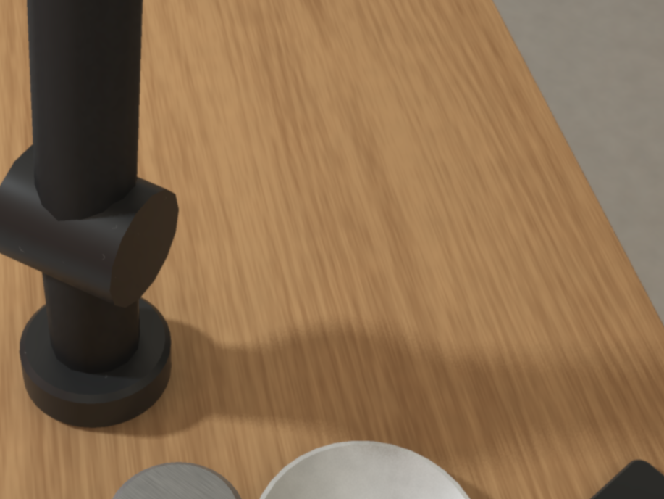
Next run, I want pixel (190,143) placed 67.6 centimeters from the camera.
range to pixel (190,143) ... 98.3 centimeters.
